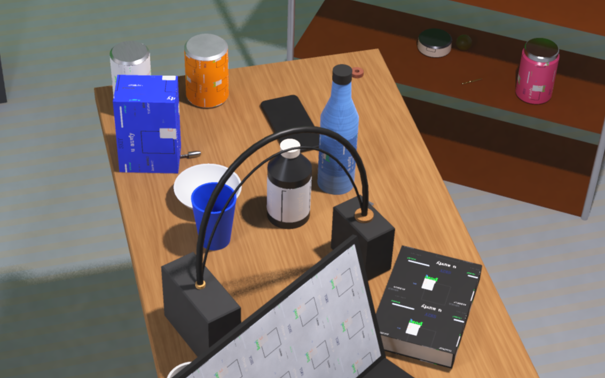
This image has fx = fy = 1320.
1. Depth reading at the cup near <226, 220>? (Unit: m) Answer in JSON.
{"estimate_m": 1.99}
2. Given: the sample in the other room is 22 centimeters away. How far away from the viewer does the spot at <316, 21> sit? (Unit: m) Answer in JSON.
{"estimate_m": 3.43}
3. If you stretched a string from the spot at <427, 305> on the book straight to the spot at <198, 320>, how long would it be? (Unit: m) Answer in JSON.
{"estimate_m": 0.34}
